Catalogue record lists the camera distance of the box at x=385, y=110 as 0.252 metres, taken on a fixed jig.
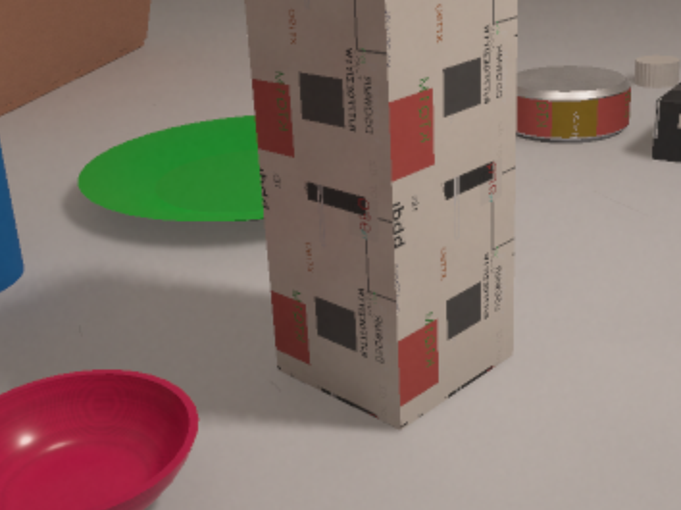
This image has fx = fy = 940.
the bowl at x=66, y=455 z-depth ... 0.282 metres.
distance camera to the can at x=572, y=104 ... 0.536 metres.
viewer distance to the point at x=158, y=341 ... 0.353 metres.
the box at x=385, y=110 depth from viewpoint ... 0.252 metres.
